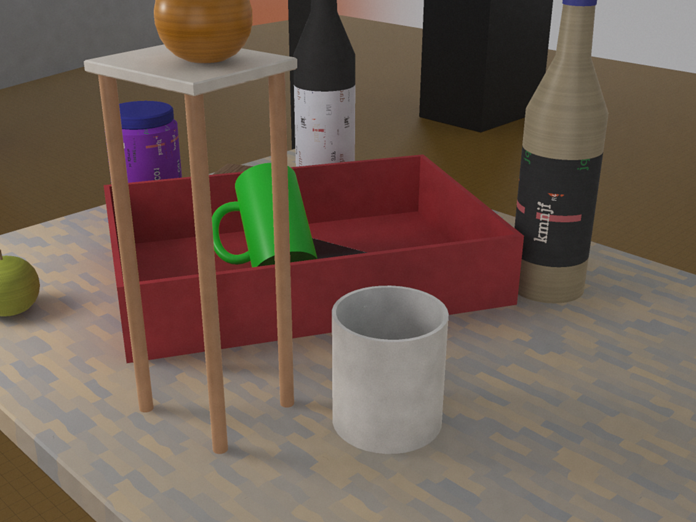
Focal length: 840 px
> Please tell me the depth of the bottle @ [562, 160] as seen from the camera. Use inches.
about 30.8 inches
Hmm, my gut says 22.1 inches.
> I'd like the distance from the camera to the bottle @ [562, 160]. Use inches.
about 30.8 inches
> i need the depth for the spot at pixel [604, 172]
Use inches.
about 134.2 inches
